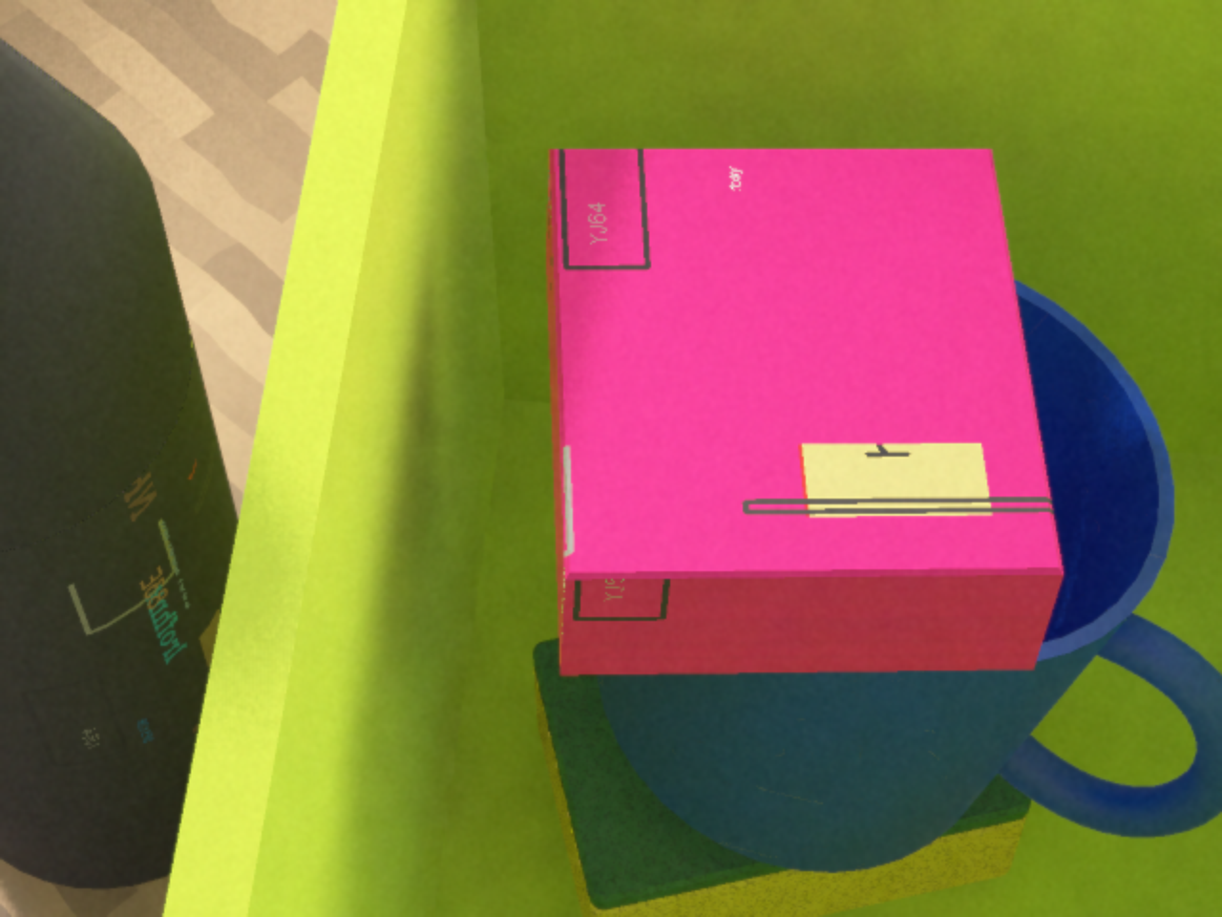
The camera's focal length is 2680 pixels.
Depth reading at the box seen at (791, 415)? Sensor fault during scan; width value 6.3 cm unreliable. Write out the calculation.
Actual size ~ 7.8 cm
Edges: (552, 412), (1033, 406)
Size in the image = sqrt((1033 - 552)**2 + (412 - 406)**2) = 481 px
Depth = focal length * actual size / size in the image = 2680 * 7.8 / 481 = 43.5 cm
